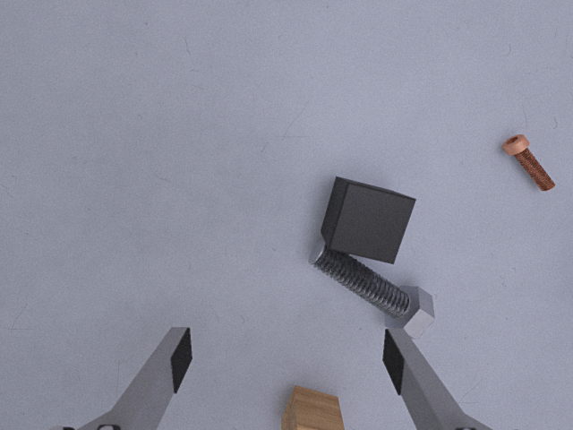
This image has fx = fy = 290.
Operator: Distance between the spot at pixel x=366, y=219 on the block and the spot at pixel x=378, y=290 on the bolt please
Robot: Somewhere around 5.4 cm.
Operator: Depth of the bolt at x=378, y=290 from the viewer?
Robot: The camera is 18.2 cm from the bolt at x=378, y=290.
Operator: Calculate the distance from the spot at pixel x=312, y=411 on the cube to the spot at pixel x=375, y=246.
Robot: Roughly 13.5 cm.
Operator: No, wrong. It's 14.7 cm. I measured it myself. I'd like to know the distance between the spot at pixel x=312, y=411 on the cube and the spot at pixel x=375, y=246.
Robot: Using the given value, 14.7 cm.
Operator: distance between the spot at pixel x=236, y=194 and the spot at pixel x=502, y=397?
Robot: I get 28.6 cm.
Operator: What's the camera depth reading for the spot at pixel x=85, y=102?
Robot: That's 19.7 cm.
